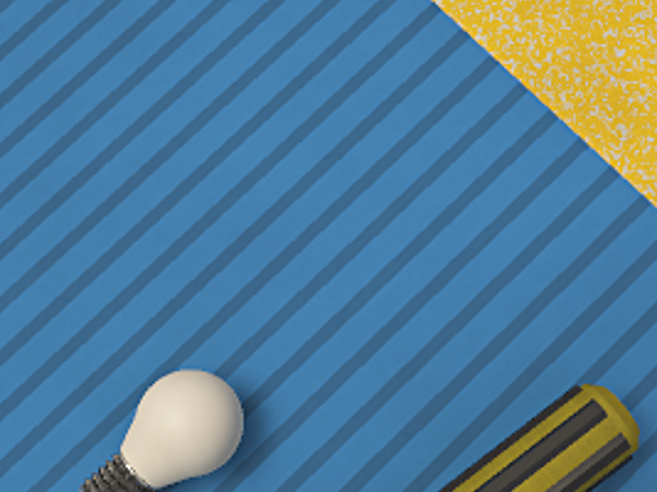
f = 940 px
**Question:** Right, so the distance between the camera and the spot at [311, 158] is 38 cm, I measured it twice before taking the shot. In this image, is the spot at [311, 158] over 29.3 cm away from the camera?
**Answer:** Yes.

